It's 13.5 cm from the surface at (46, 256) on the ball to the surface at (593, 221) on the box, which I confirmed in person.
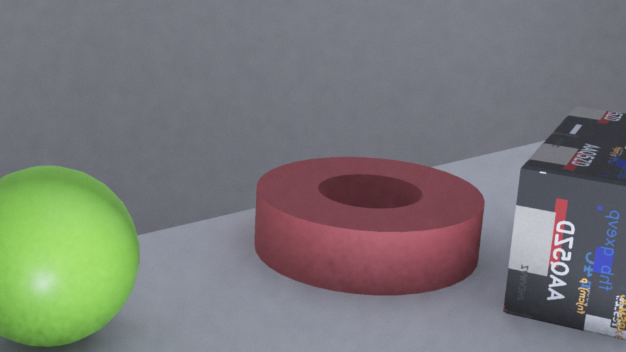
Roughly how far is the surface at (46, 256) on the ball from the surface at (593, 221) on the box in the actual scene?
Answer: Straight line: 13.5 cm.
